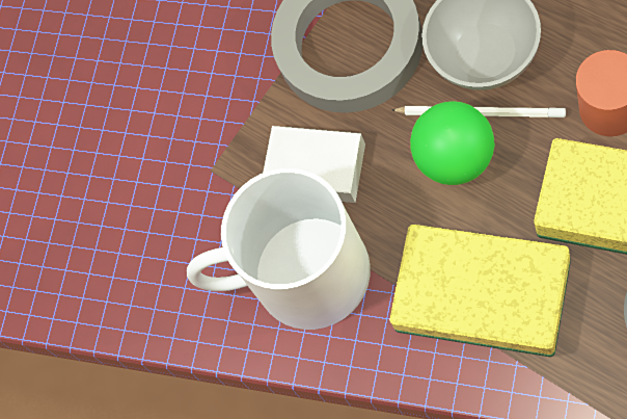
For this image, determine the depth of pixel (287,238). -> 120.4 centimetres
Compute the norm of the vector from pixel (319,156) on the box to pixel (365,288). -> 10.4 centimetres
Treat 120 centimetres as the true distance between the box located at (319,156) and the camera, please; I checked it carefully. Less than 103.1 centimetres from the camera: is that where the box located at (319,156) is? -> no
